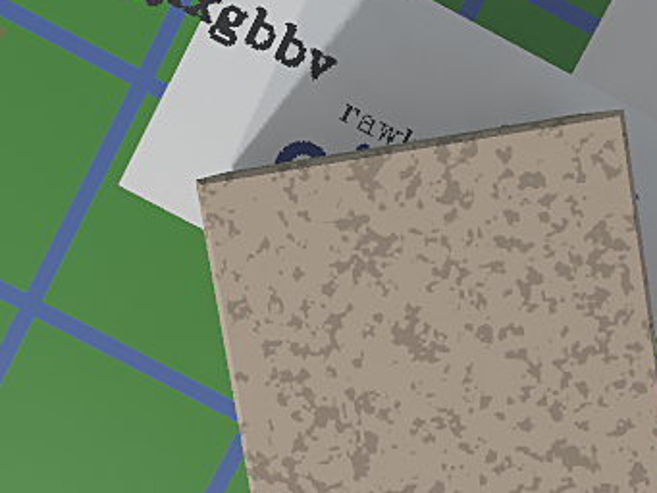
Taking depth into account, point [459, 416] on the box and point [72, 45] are 8.9cm apart.
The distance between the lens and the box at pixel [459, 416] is 17cm.
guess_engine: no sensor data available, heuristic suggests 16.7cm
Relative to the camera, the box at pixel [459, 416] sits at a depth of 17cm.
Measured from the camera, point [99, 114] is 20.7cm away.
